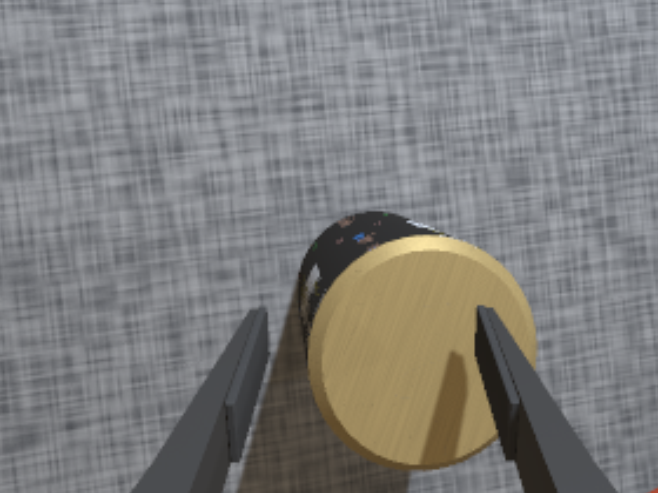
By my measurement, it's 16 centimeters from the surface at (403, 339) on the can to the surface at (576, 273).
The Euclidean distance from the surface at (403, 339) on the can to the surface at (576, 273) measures 16 centimeters.
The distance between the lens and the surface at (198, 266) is 28.8 centimeters.
